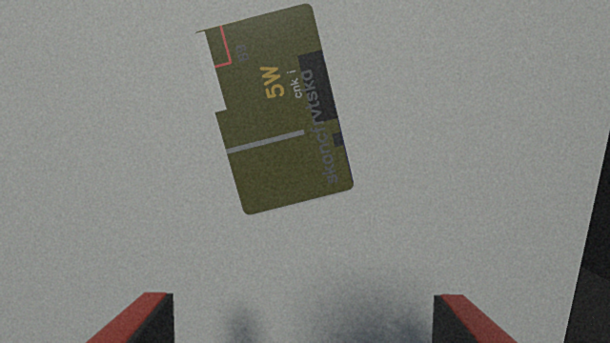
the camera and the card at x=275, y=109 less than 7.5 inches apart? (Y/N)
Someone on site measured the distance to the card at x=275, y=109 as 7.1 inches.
Y.
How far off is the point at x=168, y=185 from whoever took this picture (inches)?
Approx. 7.3 inches.
